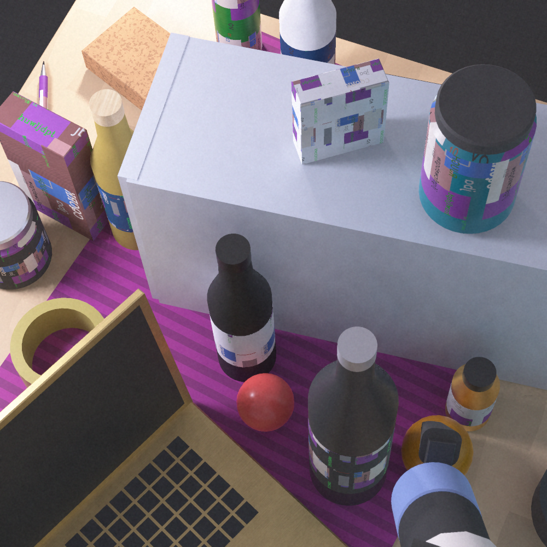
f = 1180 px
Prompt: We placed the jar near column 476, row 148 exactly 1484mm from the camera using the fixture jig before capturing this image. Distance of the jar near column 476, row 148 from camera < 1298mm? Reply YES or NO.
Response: NO

